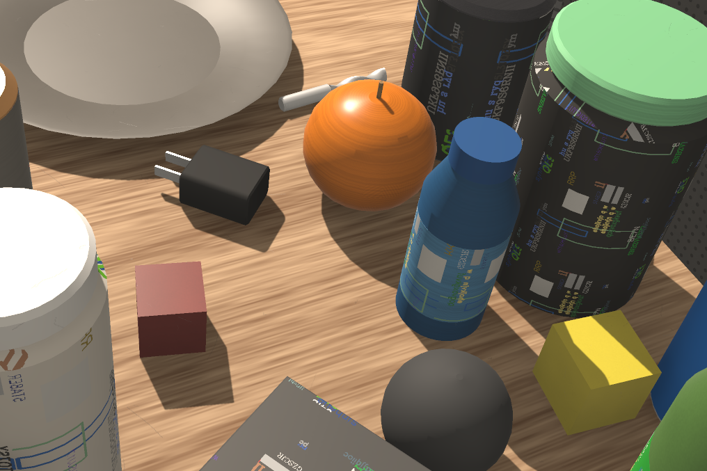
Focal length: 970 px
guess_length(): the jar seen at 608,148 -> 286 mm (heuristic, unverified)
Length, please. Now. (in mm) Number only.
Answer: 162
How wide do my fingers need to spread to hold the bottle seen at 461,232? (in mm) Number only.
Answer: 44
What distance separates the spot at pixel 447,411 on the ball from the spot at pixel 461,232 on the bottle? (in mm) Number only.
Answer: 81
